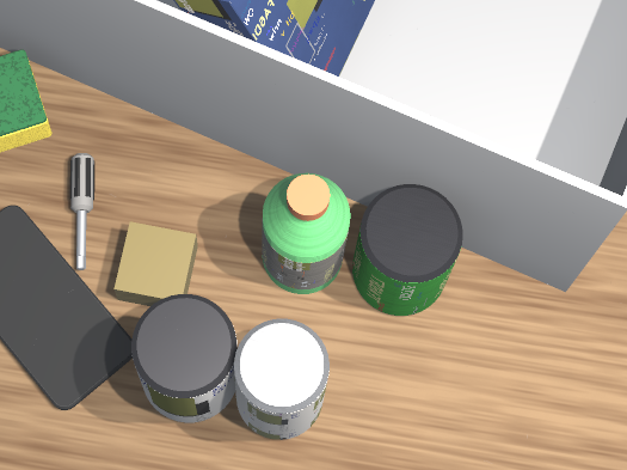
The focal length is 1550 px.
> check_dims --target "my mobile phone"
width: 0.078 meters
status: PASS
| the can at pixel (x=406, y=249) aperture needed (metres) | 0.071 |
